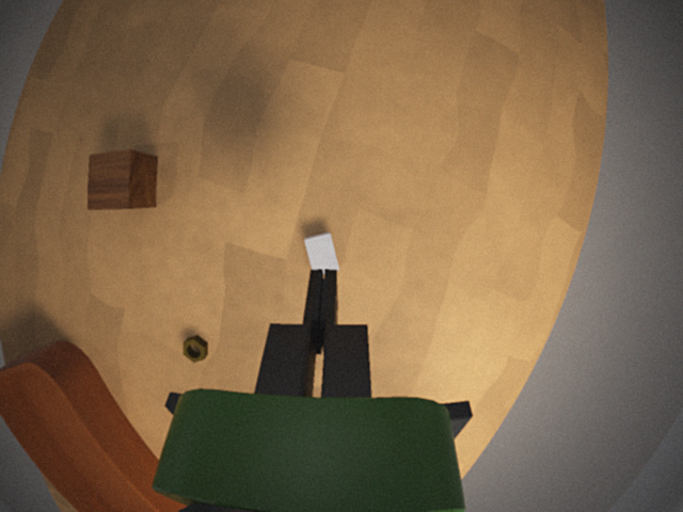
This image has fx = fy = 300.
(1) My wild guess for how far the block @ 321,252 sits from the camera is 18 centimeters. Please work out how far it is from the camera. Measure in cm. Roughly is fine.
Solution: Approx. 21 centimeters.
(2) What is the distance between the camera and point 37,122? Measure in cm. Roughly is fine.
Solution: Approx. 17 centimeters.
